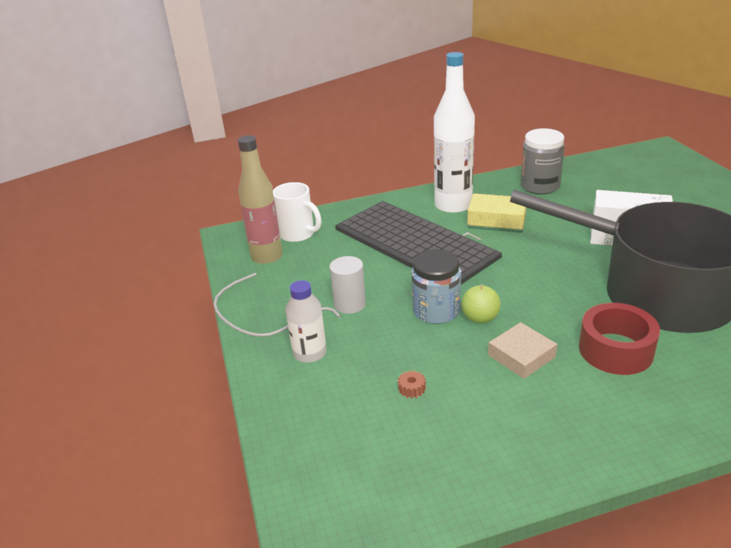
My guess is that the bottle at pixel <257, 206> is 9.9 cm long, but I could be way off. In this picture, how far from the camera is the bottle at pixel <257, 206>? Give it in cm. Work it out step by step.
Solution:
Real span ≈ 23.7 cm
Endpoints: (246, 136), (267, 263)
Span in the image = √((267 - 246)² + (263 - 136)²) = 129 px
Focal length ≈ 670 px
Depth = focal length · real span / span in the image = 670 · 23.7 / 129 = 123.1 cm
